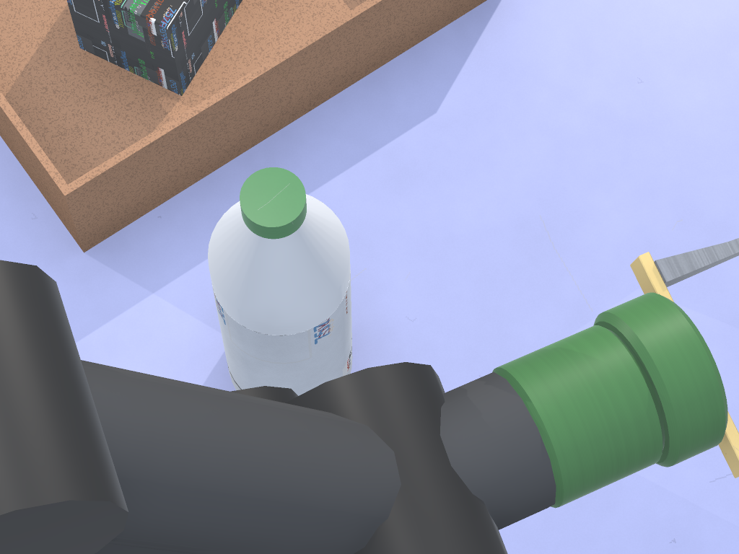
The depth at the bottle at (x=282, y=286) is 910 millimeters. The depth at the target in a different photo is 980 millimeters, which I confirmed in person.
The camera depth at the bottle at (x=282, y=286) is 910 millimeters.
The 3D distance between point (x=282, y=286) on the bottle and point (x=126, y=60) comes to 270 millimeters.
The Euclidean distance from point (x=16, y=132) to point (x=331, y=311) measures 224 millimeters.
